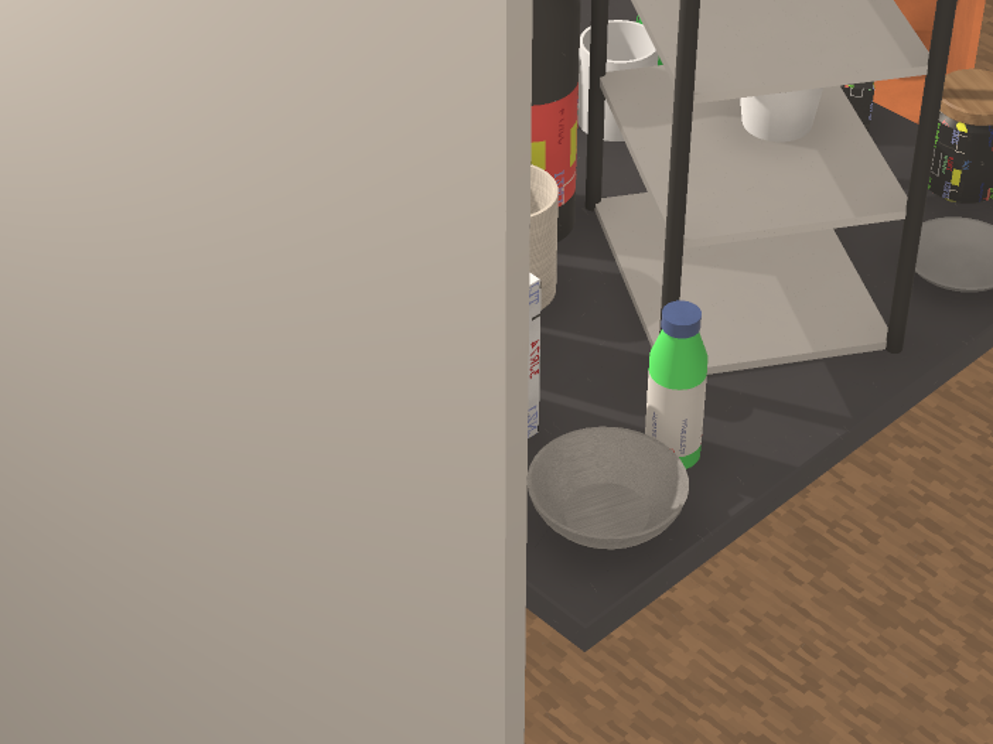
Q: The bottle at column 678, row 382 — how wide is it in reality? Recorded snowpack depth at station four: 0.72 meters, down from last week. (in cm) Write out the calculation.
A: Distance ≈ 167.0 cm
Endpoints: (649, 382), (705, 386)
Size in pixels = √((705 − 649)² + (386 − 382)²) = 56 px
Focal length ≈ 2160 px
Physical size = distance × size in pixels / focal length = 167.0 × 56 / 2160 = 4.3 cm
